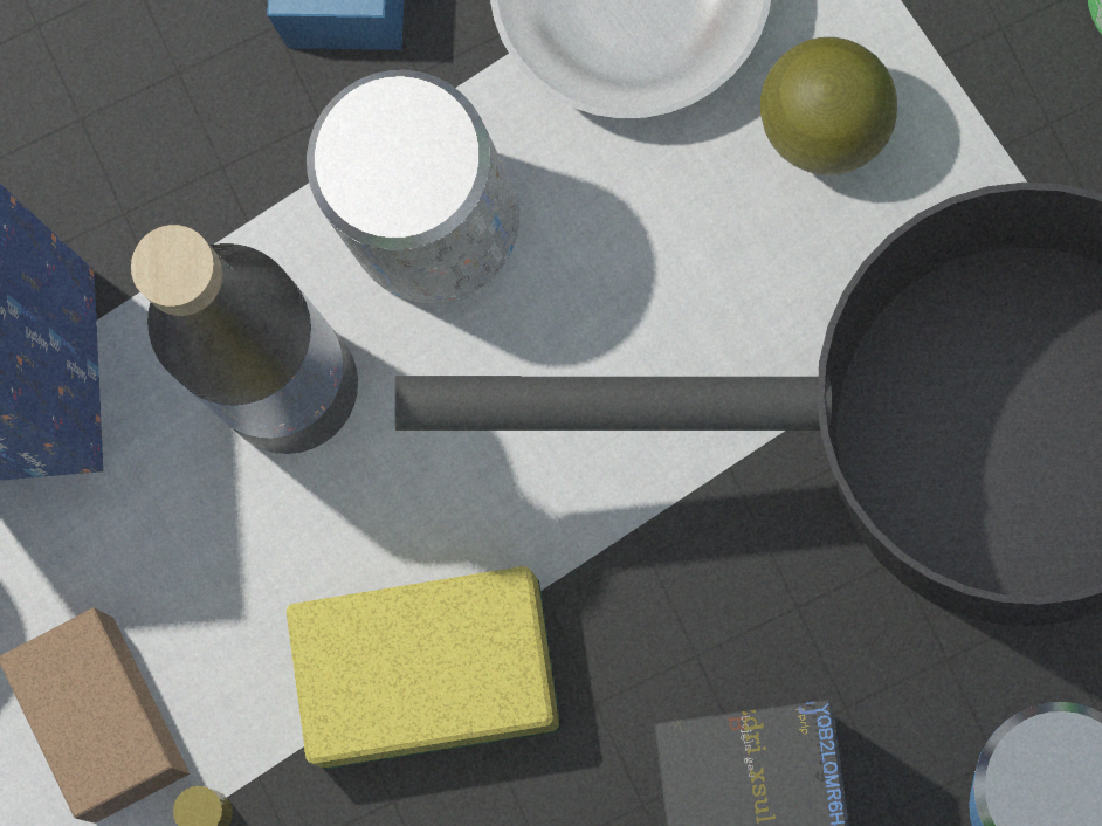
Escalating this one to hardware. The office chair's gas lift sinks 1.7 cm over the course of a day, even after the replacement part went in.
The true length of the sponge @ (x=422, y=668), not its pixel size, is 11 cm.
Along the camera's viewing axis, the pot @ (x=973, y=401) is 144 cm out.
